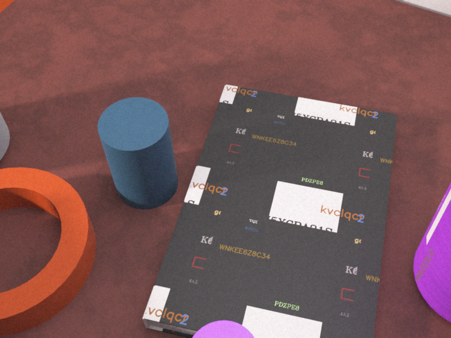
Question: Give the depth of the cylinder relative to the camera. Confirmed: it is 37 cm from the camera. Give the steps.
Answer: Distance from the camera ≈ 37.0 cm (your figure)
So the depth is 37.0 cm.
